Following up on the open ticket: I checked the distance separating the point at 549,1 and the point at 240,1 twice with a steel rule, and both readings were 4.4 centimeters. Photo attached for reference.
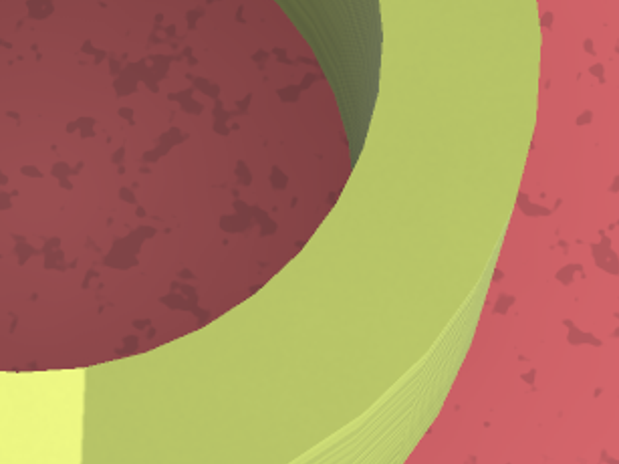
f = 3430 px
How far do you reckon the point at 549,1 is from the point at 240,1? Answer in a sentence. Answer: I get 4.4 centimeters.
